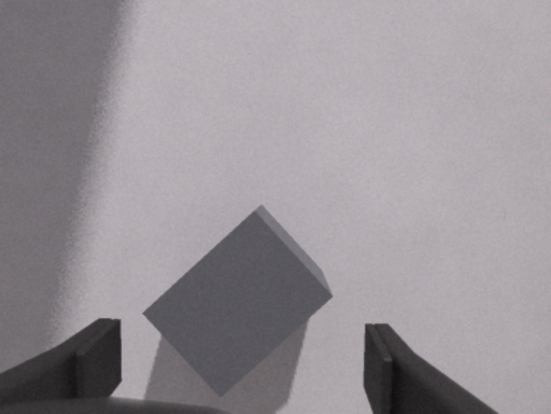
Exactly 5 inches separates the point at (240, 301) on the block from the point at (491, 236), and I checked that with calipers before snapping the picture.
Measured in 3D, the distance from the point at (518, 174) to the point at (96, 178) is 8 inches.
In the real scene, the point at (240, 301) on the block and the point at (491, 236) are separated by 5 inches, point to point.
